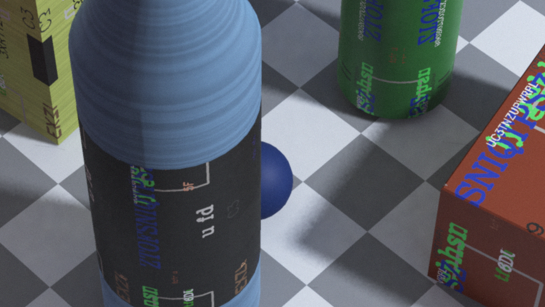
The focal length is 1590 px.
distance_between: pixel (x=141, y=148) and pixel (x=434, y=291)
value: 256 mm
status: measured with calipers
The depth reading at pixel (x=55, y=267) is 941 mm.
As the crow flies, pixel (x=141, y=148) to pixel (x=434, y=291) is 256 mm.
